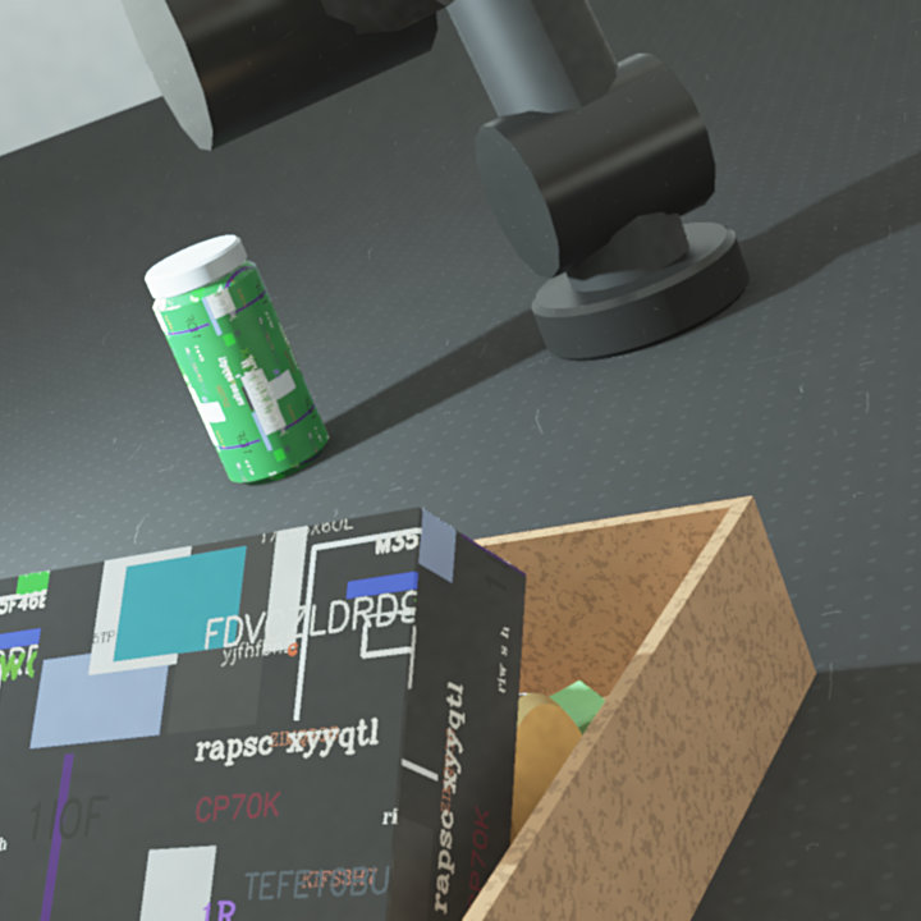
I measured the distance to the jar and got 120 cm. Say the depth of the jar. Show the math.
Depth = 120.0 cm, as given
Answer: 120.0 cm
